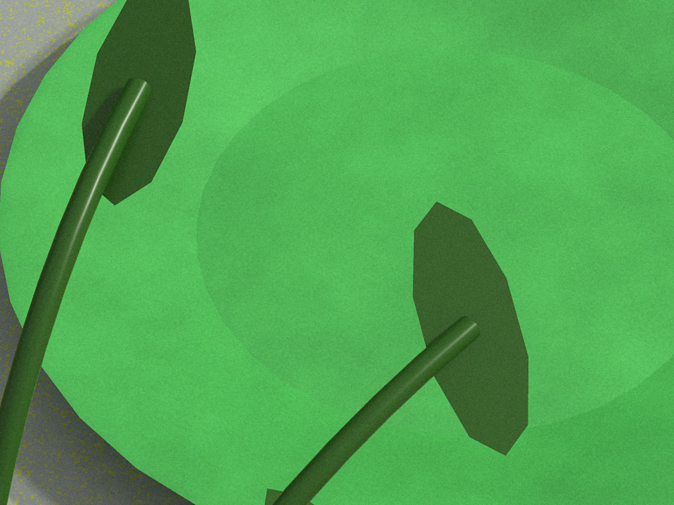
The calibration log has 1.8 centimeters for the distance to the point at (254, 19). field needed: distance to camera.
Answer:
That 1.8 centimeters doesn't fit this picture. I'd estimate 72.3 centimeters.
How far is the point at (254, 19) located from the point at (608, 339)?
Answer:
16.4 centimeters.
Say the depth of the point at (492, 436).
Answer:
33.9 centimeters.
